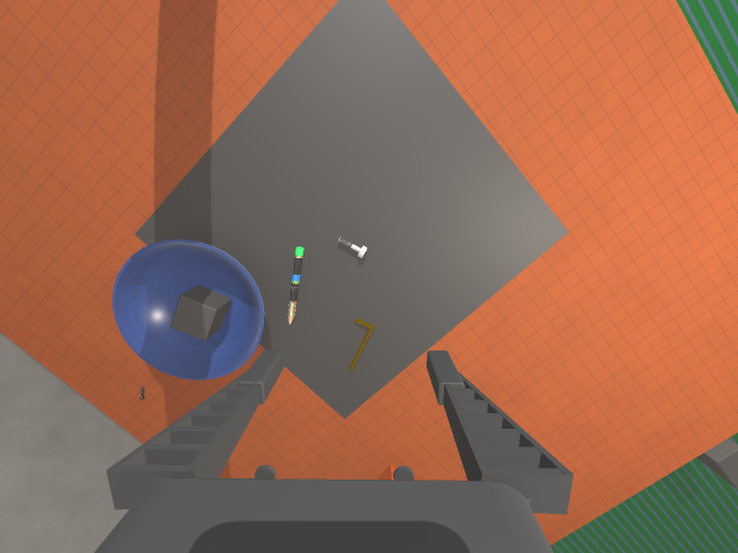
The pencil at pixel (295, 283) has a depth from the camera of 0.379 meters.
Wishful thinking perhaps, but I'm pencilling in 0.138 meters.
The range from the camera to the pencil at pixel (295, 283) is 0.379 meters.
